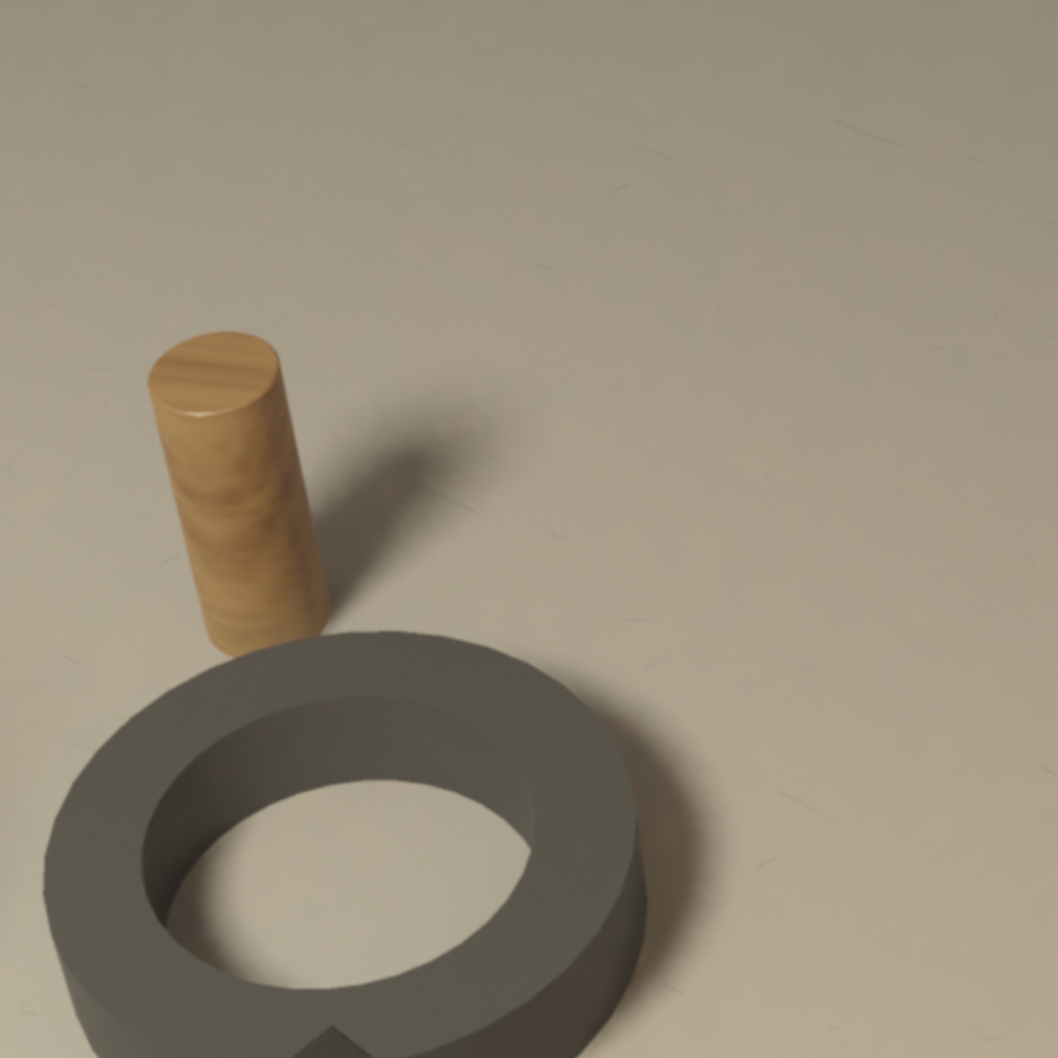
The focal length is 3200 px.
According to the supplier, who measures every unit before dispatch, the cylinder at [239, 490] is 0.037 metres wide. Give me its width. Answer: Edge to edge, the cylinder at [239, 490] spans 0.037 metres.
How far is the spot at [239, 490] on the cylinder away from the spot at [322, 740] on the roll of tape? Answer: The Euclidean distance from the spot at [239, 490] on the cylinder to the spot at [322, 740] on the roll of tape measures 0.075 metres.
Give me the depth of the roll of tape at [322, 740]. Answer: Measured from the camera, the roll of tape at [322, 740] is 0.894 metres away.
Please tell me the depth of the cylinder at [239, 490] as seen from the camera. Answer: The cylinder at [239, 490] sits 0.907 metres from the camera.
